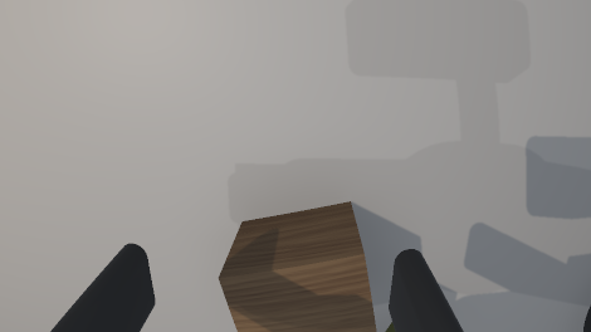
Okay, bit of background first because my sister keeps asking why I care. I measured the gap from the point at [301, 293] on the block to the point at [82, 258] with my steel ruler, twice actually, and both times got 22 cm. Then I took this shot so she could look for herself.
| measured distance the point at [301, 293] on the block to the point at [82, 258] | 22 cm. |
